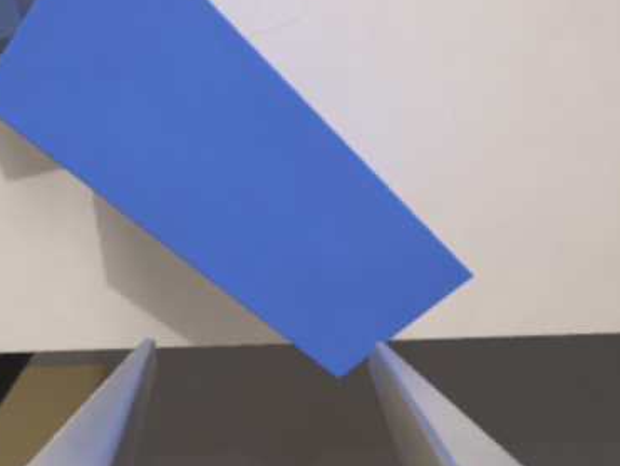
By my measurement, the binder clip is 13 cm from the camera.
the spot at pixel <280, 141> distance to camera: 12.7 cm
